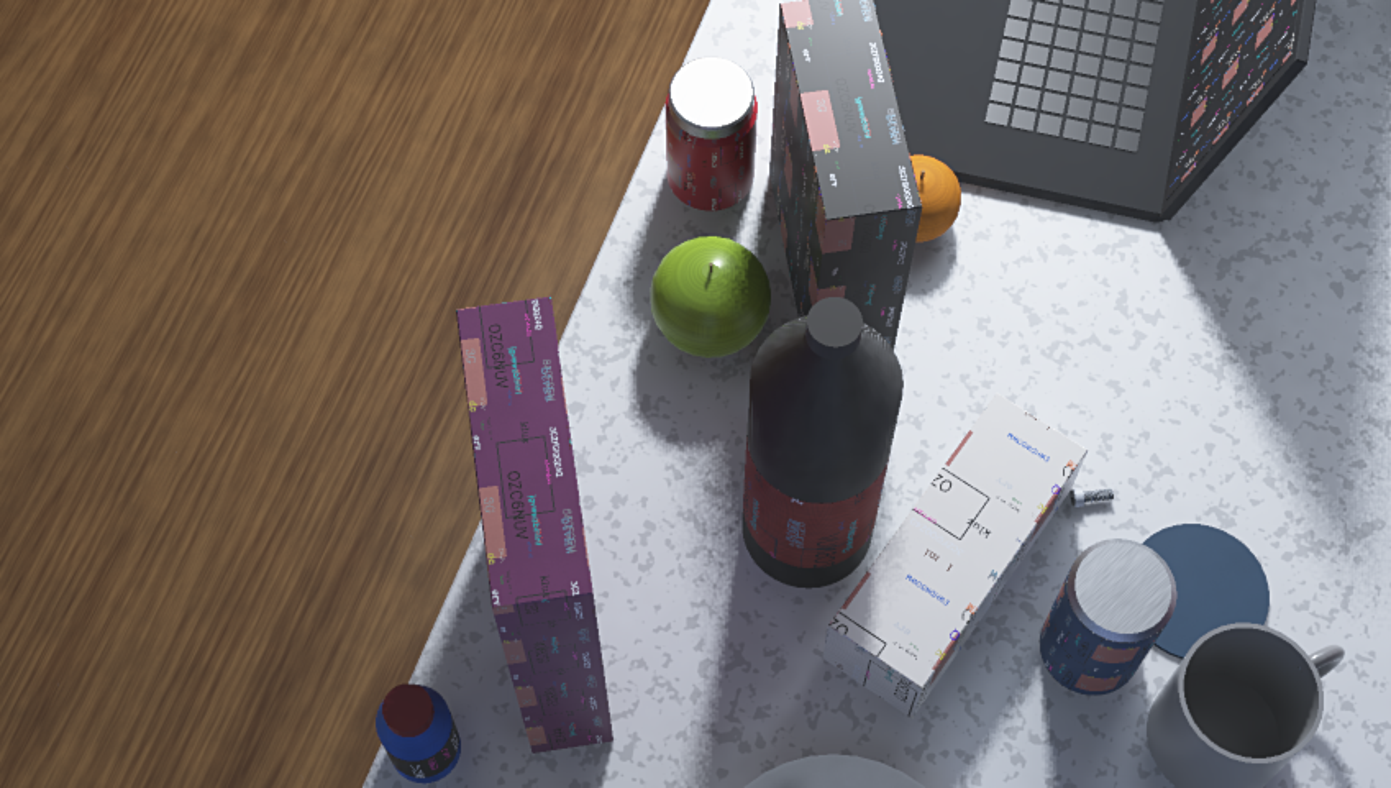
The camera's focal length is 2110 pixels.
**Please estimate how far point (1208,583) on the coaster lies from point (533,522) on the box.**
The distance is about 20.4 inches.

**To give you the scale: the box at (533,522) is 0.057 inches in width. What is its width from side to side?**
Roughly 2 inches. The 0.057 inches figure must have the wrong number or unit.

